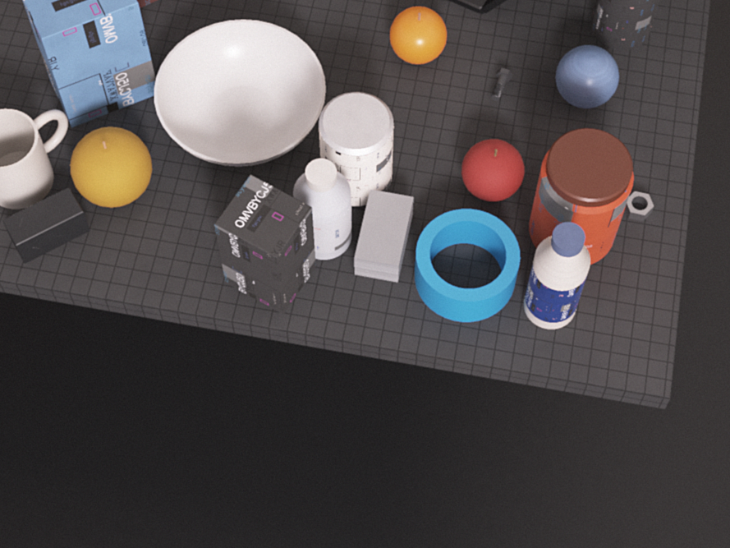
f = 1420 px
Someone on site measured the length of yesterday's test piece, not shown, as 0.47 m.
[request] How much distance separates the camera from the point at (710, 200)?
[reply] 2.54 m
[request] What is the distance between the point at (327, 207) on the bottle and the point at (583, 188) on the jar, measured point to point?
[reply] 0.24 m
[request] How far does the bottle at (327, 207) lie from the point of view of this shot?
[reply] 1.37 m
